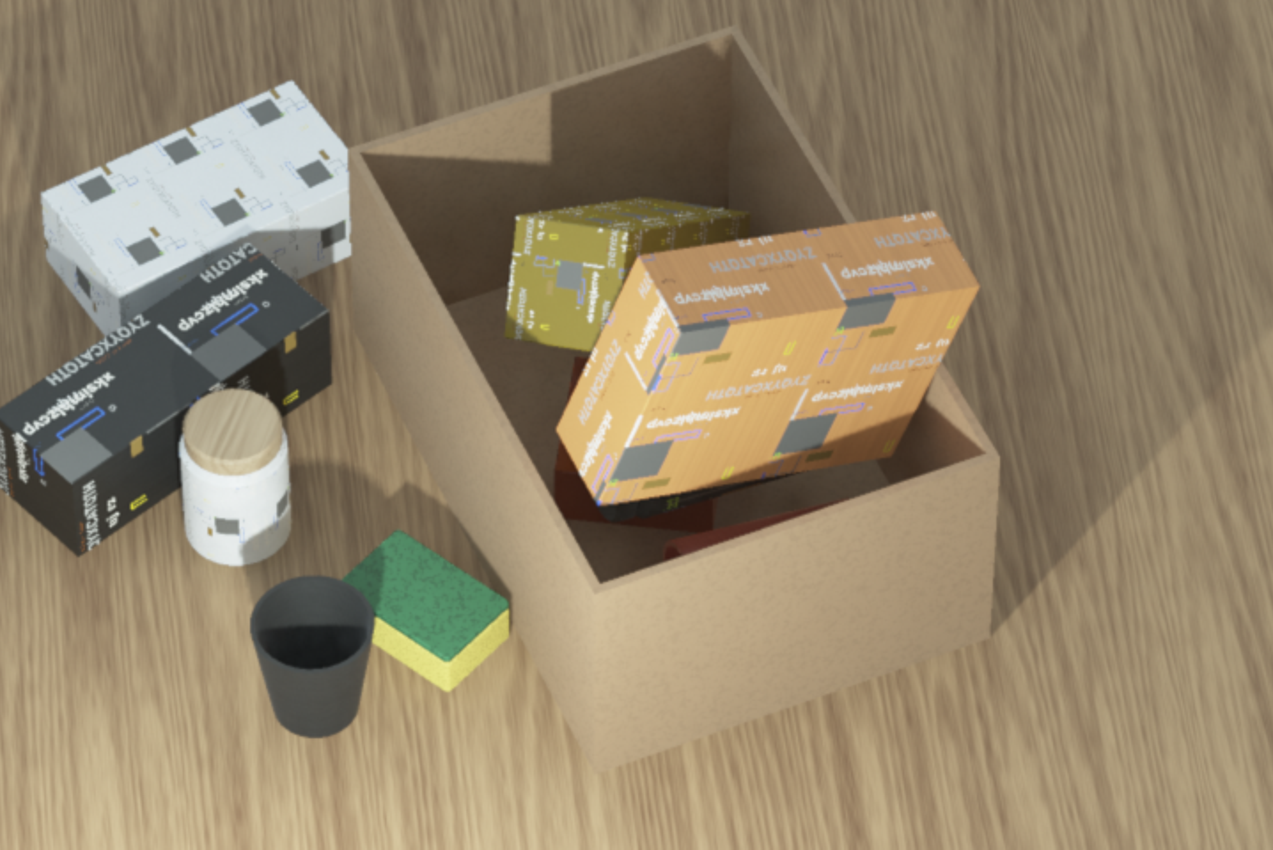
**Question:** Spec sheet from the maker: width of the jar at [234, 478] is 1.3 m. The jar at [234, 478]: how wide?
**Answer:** It looks closer to 0.06 m, so I'd double-check that 1.3 m.

